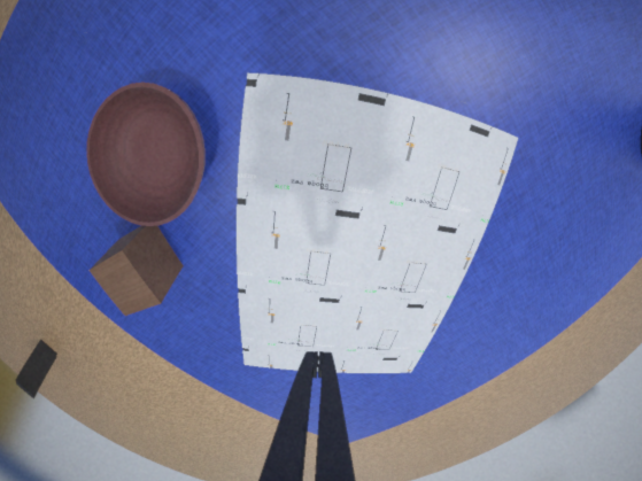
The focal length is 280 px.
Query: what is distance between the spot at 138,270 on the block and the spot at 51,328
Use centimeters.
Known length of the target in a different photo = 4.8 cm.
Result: 207.5 cm
